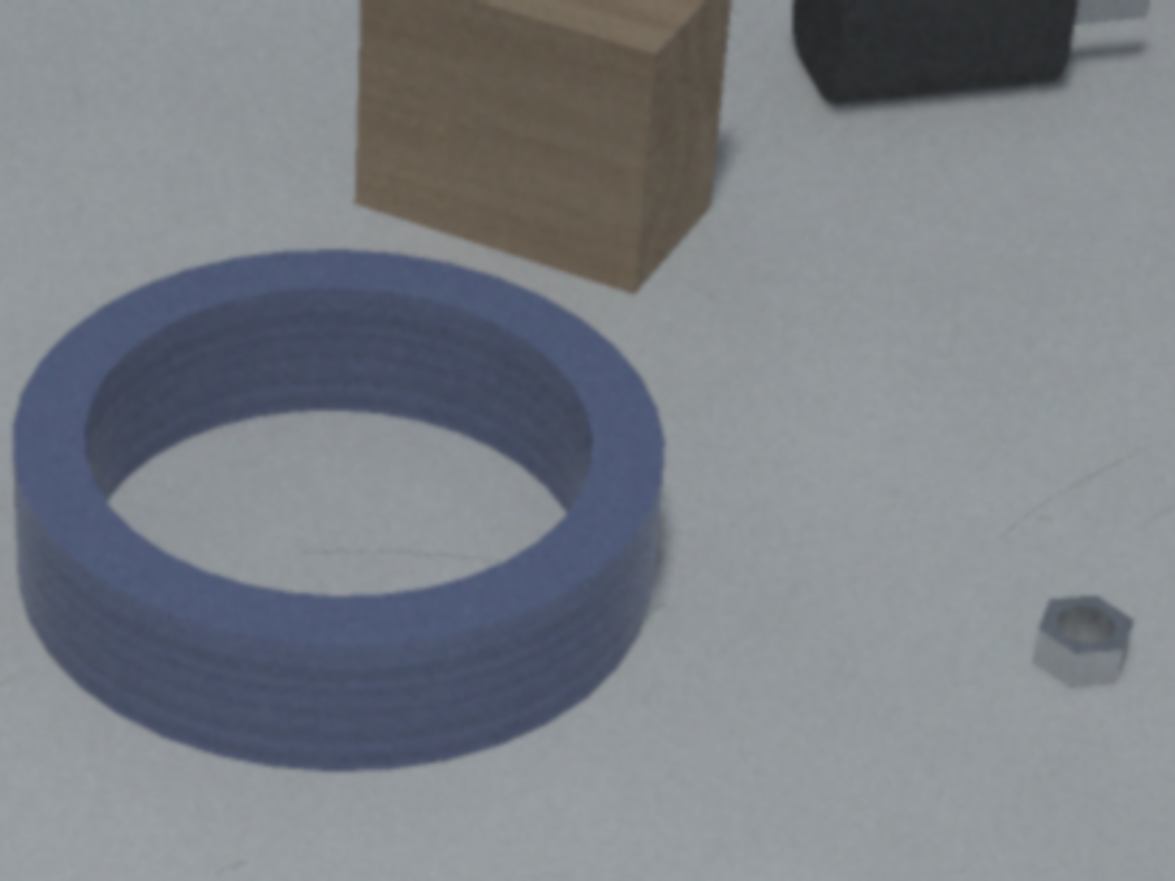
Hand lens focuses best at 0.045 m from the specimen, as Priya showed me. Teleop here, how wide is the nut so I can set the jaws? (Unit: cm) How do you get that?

Distance ≈ 56.9 cm
Edge pixels: (1038, 630), (1125, 652)
Size in pixels = √((1125 − 1038)² + (652 − 630)²) = 90 px
Focal length ≈ 3860 px
True size = distance × size in pixels / focal length = 56.9 × 90 / 3860 = 1.3 cm
